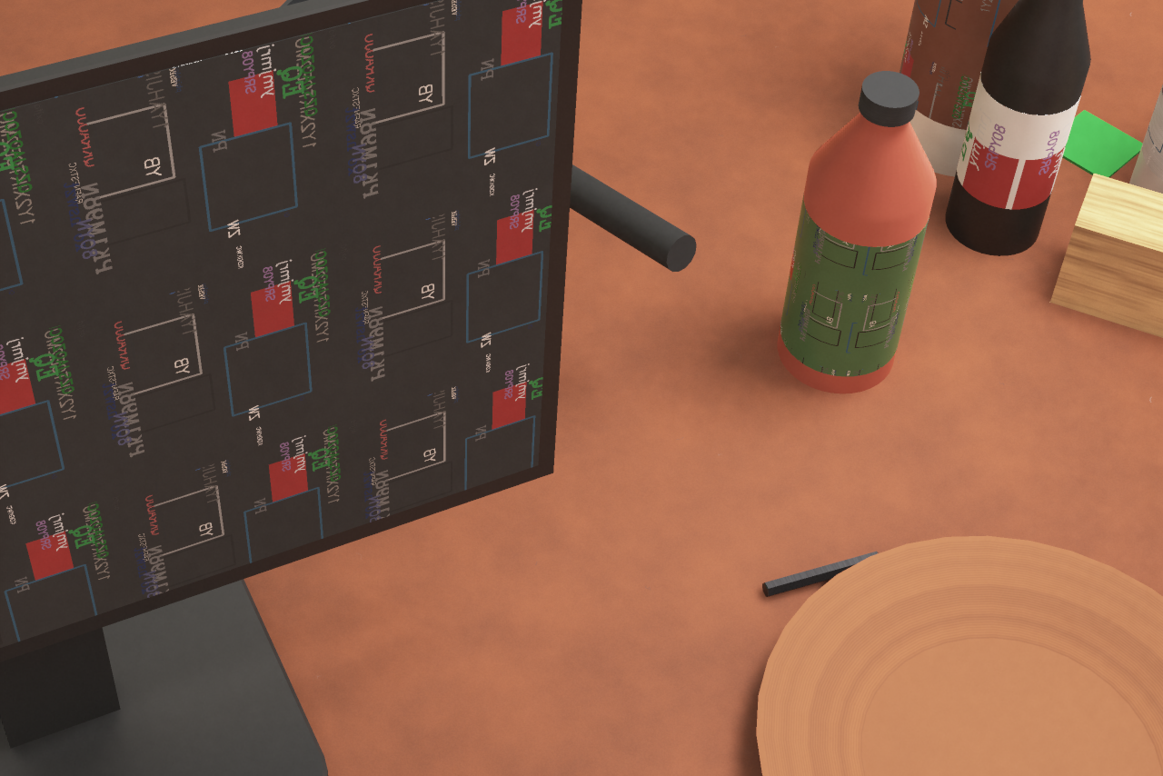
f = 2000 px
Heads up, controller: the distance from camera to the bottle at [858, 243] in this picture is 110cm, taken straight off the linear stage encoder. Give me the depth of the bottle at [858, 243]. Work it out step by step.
Distance from the camera = 110.0 cm (given)
No estimate is needed, so the answer is 110.0 cm.
